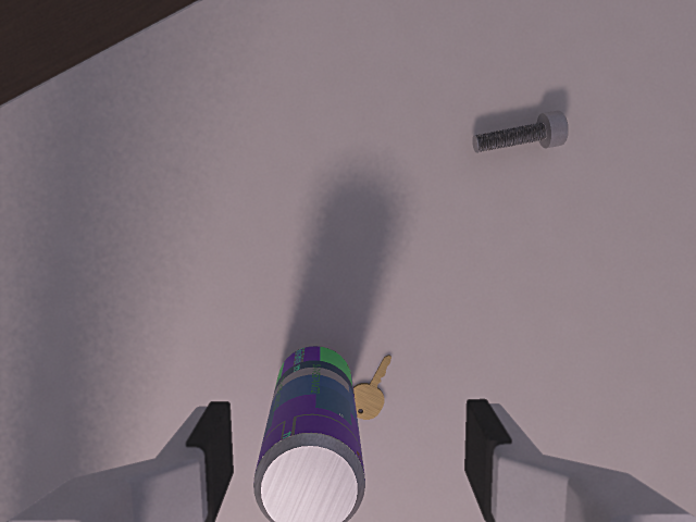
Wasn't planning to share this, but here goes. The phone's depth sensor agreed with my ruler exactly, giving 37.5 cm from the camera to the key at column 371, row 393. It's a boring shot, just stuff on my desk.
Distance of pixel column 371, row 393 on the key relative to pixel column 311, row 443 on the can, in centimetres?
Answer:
~14 cm
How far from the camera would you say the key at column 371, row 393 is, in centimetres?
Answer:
37.5 cm
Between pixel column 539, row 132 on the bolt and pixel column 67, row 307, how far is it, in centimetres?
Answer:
~33.8 cm
